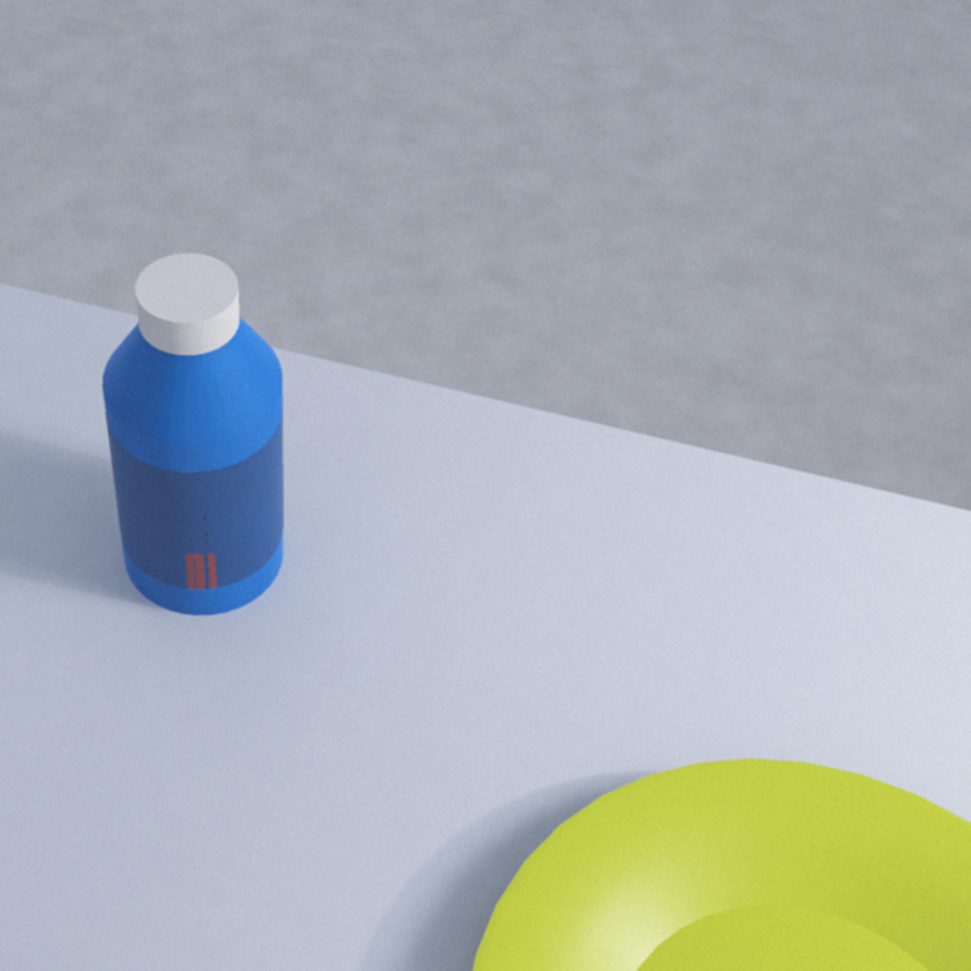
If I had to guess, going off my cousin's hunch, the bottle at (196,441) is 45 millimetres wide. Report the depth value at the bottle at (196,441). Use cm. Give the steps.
Physical size ~ 5.4 cm
Opposite edges: (108, 437), (283, 432)
Size in the image = sqrt((283 - 108)**2 + (437 - 432)**2) = 175 px
Focal length ~ 1580 px
Depth = focal length * physical size / size in the image = 1580 * 5.4 / 175 = 48.8 cm
